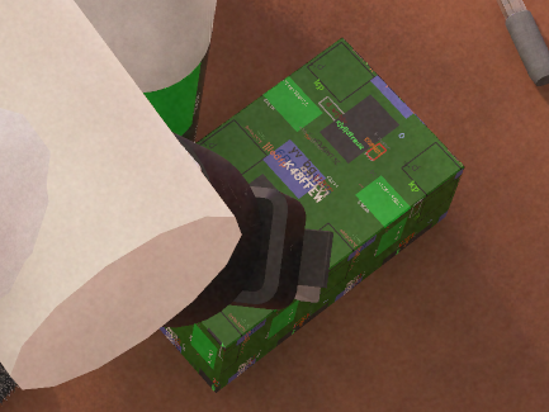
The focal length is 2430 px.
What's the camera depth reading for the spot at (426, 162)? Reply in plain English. Depth: 1257 mm.
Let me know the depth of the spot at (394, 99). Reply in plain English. Its depth is about 1270 mm.
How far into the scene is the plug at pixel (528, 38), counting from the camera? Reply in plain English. Roughly 1351 mm.
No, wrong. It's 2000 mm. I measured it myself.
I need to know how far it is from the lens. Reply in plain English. That's 2000 mm.
